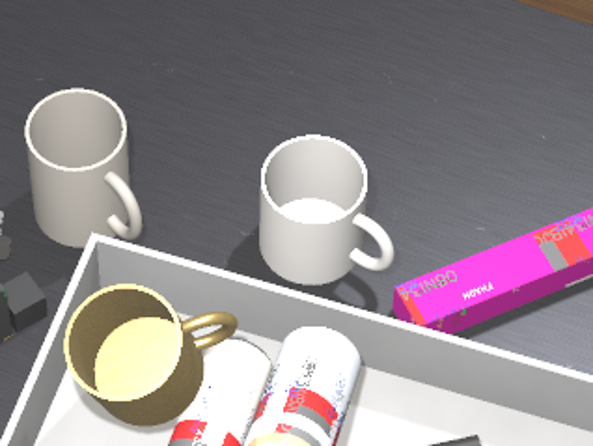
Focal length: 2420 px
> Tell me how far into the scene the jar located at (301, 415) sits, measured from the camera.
The jar located at (301, 415) sits 174 cm from the camera.
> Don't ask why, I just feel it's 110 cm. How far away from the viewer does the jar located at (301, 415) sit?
The camera is separated from the jar located at (301, 415) by 174 cm.
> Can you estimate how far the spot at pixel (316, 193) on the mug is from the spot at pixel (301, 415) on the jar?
The 3D distance between the spot at pixel (301, 415) on the jar and the spot at pixel (316, 193) on the mug comes to 27 cm.
